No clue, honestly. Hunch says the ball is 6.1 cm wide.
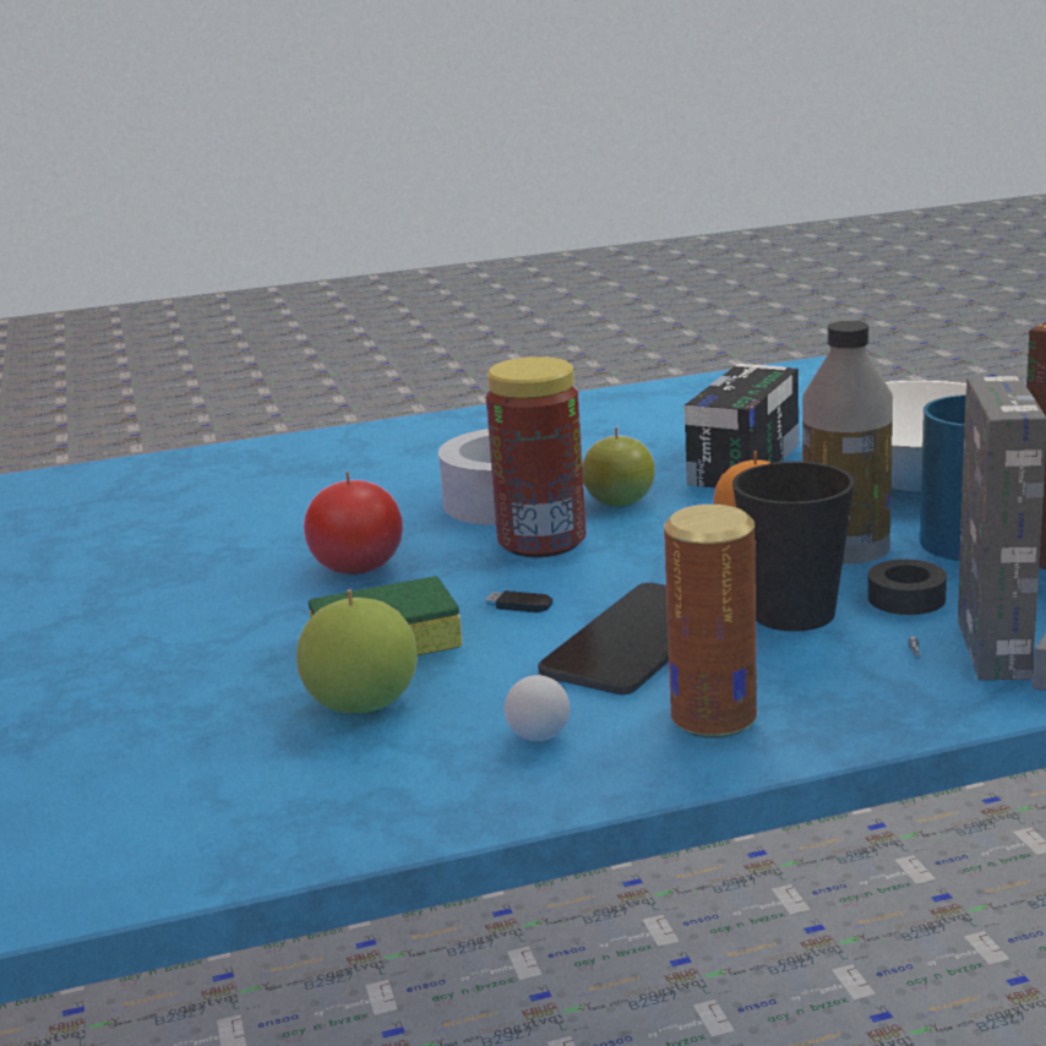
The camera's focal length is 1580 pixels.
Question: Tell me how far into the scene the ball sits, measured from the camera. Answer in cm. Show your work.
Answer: Physical span ≈ 3.8 cm
Opposite edges: (505, 709), (568, 709)
Span in the image = 568 - 505 = 63 px
Distance = focal length * physical span / span in the image = 1580 * 3.8 / 63 = 95.3 cm
